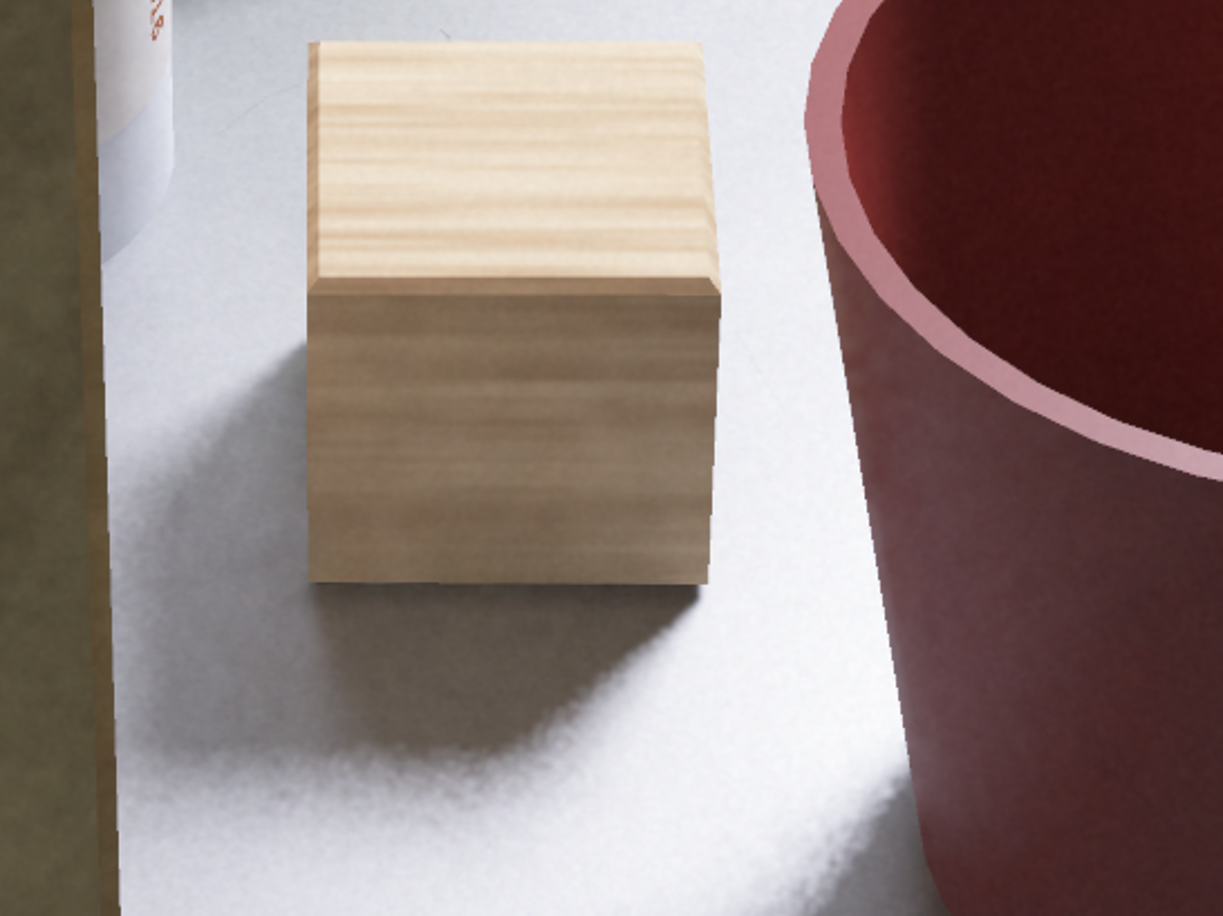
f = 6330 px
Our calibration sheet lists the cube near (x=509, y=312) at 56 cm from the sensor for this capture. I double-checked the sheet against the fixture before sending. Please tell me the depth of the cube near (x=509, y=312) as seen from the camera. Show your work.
Distance from the camera: about 56.0 cm, as given
So the depth is 56.0 cm.
